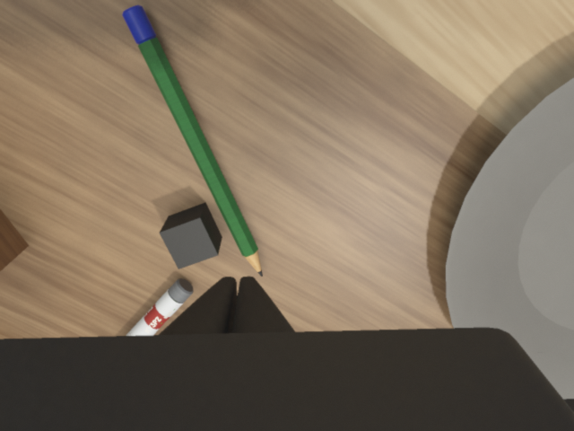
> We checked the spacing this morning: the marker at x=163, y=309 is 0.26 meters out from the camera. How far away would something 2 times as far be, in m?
0.52 meters.
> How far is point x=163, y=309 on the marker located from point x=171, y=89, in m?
0.122 meters.
